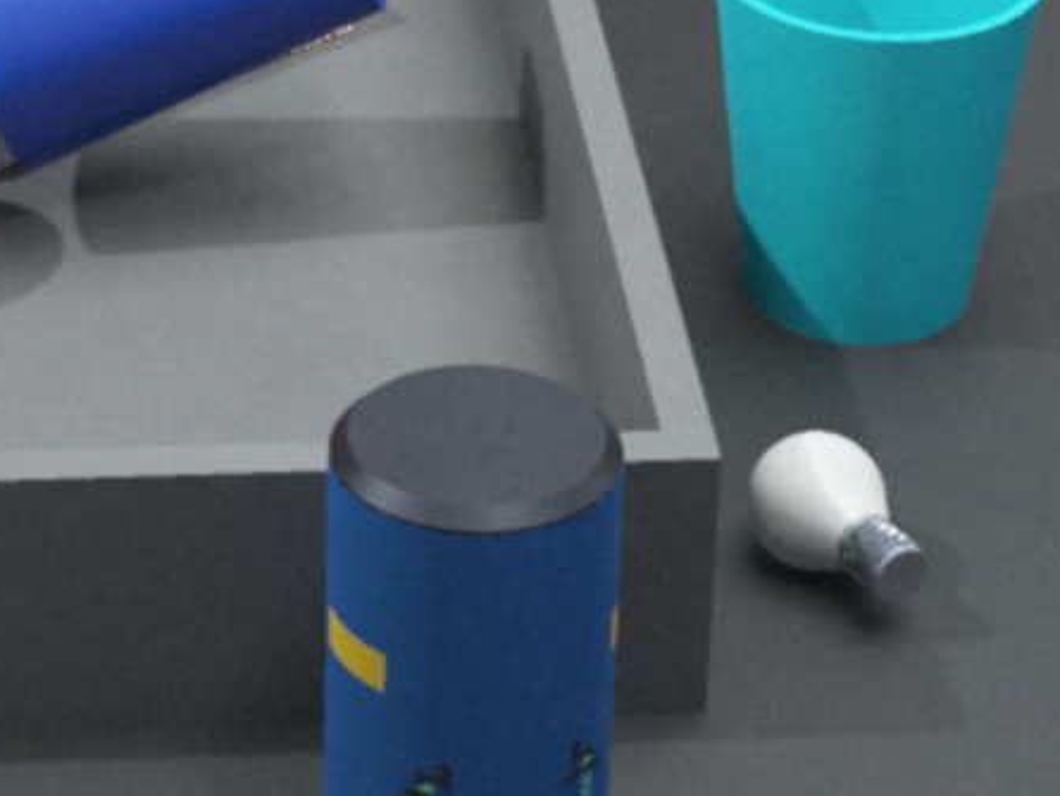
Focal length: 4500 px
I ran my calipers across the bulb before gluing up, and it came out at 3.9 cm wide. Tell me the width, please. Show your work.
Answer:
Actual size = 3.9 cm, as given
No estimate is needed, so the answer is 3.9 cm.
